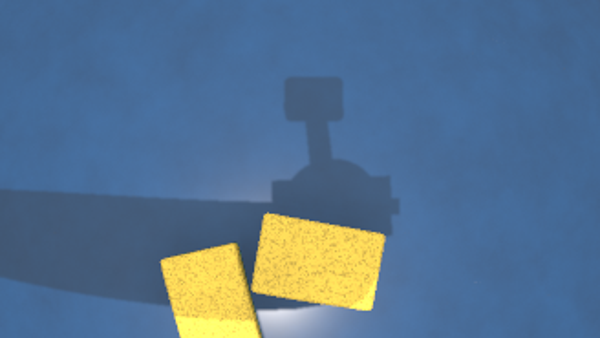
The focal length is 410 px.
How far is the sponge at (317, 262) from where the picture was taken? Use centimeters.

33.3 cm

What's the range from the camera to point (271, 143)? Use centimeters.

38 cm

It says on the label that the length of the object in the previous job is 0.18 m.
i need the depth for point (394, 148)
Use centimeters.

38.3 cm

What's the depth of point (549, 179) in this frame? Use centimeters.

38.5 cm

